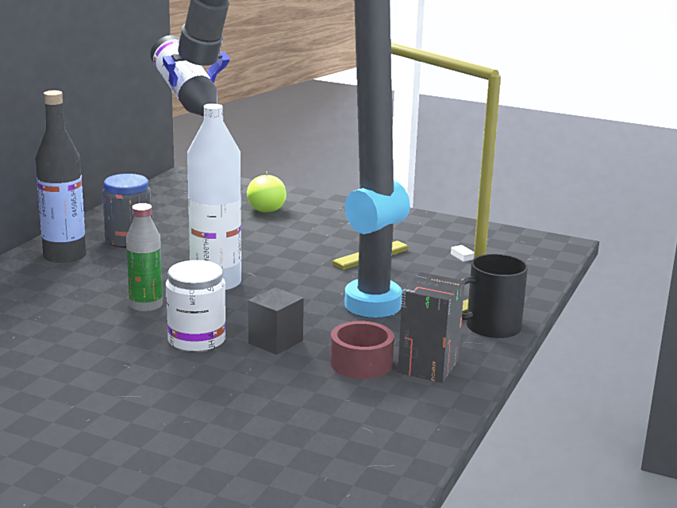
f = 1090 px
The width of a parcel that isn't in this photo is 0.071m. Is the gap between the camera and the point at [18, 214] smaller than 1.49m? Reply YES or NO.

NO

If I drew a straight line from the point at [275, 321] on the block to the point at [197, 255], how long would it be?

0.28m

